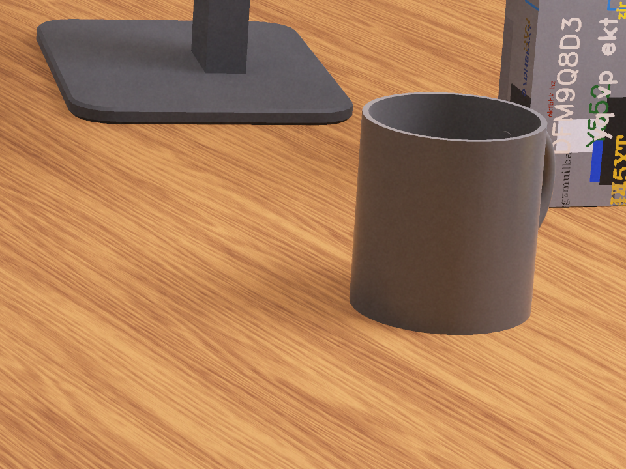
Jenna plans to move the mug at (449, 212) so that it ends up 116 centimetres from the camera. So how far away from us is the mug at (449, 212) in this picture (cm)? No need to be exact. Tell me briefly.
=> It's about 143 centimetres away.
